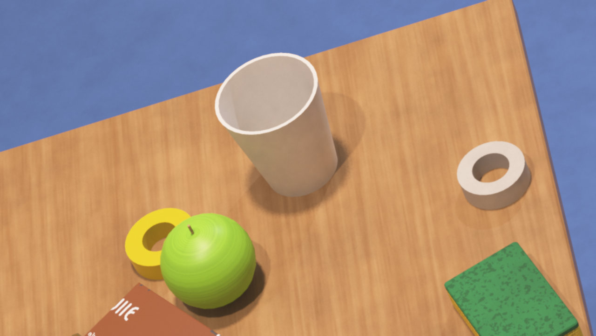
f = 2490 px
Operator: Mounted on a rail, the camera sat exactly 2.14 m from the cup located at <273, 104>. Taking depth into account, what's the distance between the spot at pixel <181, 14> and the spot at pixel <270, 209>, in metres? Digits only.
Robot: 1.6
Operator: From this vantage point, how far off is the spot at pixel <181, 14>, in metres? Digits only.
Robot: 3.7
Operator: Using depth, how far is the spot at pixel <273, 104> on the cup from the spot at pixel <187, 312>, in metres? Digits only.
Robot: 0.2
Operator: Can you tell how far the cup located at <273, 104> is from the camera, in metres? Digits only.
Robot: 2.14
